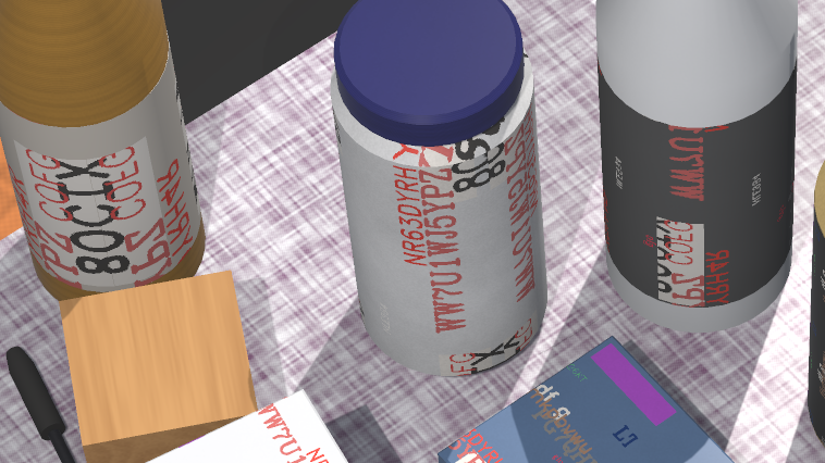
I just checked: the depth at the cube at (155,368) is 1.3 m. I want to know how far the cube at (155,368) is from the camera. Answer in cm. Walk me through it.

Distance = 130.0 cm, as given
No estimate is needed, so the answer is 130.0 cm.
